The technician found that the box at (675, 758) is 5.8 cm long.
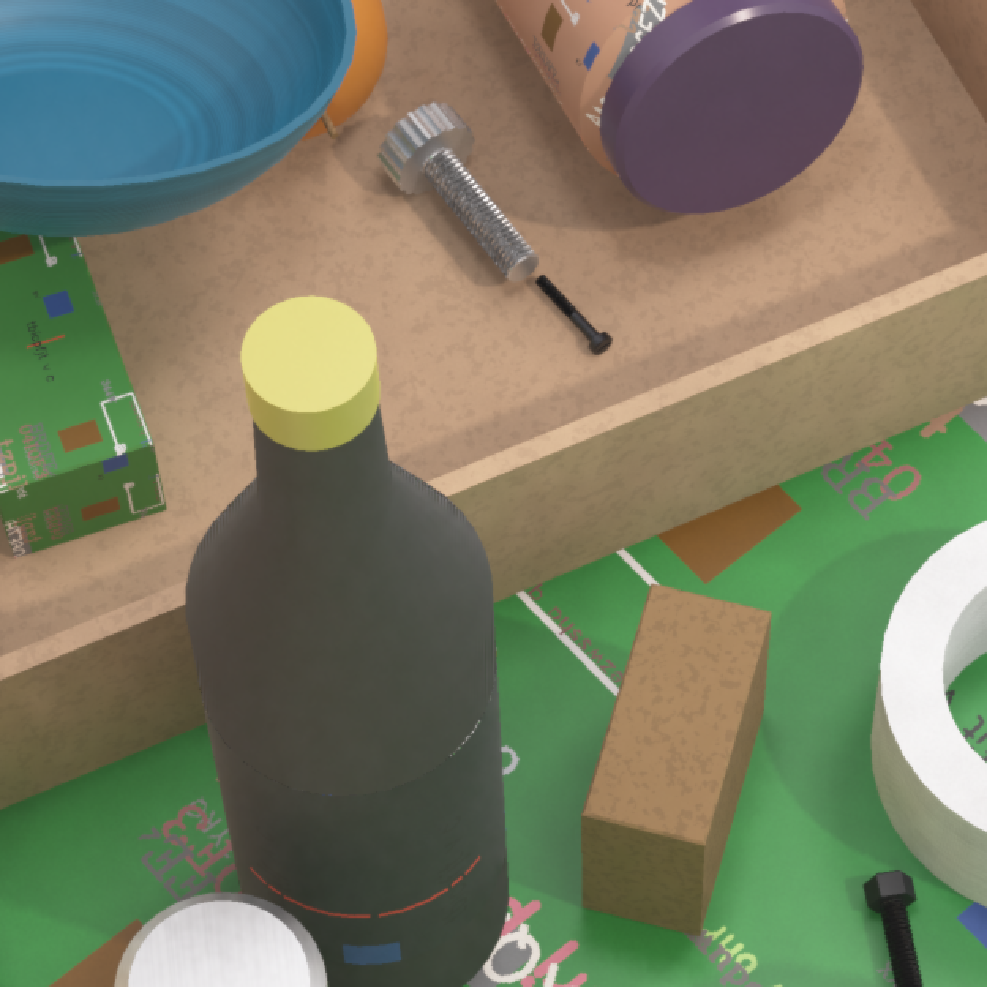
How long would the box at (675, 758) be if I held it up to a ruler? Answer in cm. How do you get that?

True size = 5.8 cm (as stated)
Answer: 5.8 cm
